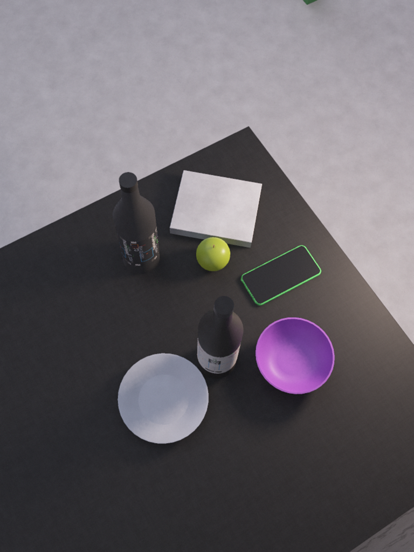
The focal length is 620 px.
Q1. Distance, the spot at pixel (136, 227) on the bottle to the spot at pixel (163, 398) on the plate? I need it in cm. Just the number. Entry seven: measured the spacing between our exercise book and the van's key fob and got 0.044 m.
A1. 32.8

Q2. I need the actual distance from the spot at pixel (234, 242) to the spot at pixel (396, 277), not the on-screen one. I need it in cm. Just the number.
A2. 105.8

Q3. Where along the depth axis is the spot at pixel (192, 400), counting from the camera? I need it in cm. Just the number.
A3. 117

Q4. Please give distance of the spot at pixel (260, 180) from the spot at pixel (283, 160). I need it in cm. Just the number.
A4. 101

